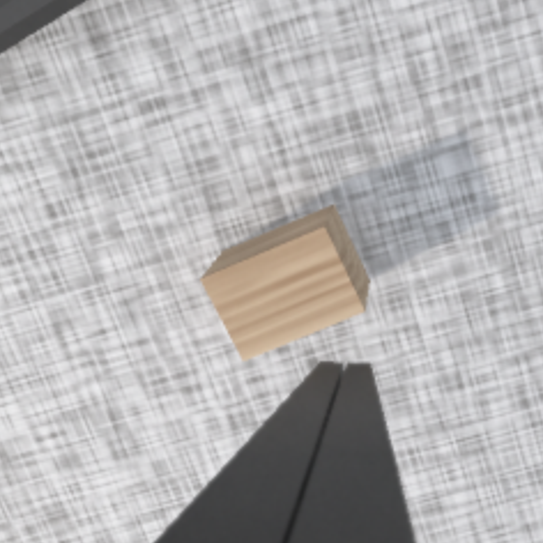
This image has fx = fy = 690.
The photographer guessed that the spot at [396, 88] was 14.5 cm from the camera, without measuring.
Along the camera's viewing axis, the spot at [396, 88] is 19.2 cm out.
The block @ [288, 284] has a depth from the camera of 19.5 cm.
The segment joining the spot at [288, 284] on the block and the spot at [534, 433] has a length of 9.9 cm.
